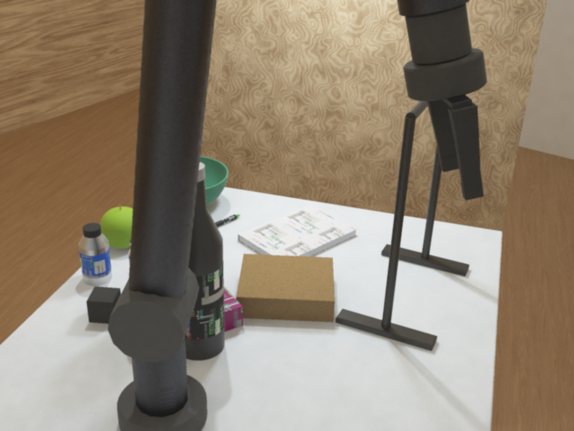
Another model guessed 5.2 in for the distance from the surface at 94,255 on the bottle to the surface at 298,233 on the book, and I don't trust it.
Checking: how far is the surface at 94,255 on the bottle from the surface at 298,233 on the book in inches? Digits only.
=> 15.3
